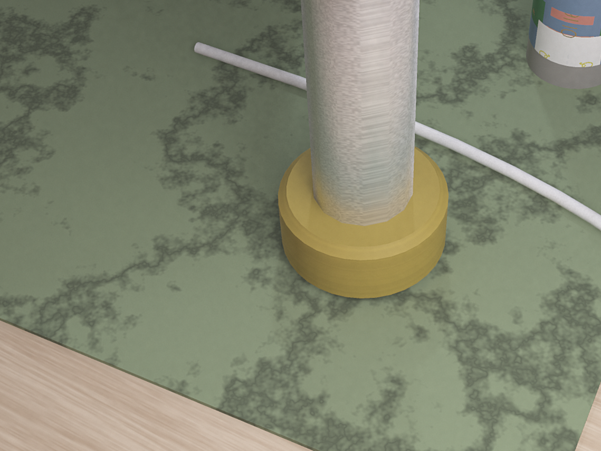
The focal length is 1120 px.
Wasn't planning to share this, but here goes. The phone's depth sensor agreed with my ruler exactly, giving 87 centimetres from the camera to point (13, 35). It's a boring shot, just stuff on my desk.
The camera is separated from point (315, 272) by 68 centimetres.
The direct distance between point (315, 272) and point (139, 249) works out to 12 centimetres.
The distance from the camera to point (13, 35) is 87 centimetres.
